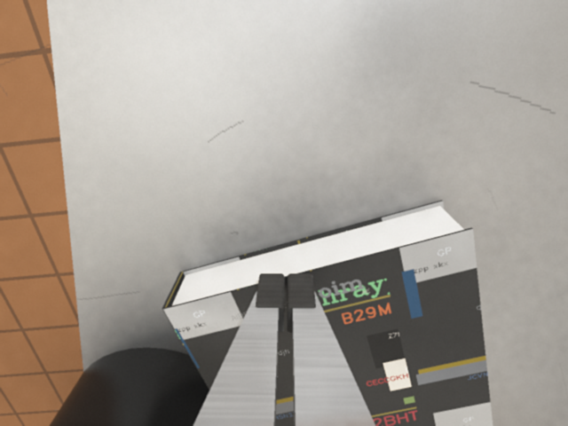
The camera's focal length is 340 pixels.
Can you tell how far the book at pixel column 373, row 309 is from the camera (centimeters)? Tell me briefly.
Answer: Roughly 13.7 centimeters.
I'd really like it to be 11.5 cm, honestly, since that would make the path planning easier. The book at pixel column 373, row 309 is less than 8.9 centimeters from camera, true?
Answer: No
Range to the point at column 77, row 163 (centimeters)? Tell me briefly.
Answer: The point at column 77, row 163 sits about 14.1 centimeters away.
